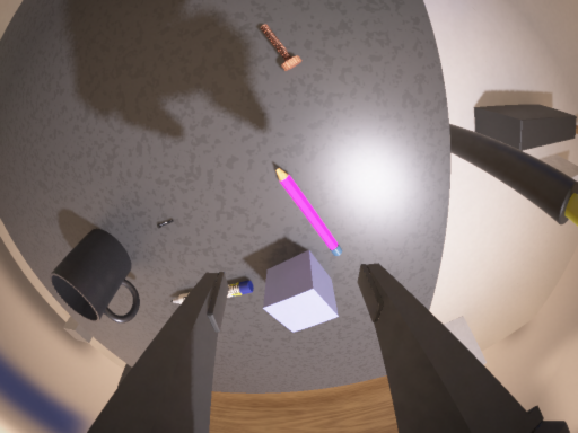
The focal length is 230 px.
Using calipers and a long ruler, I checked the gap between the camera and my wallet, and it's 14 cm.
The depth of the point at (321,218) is 21 cm.
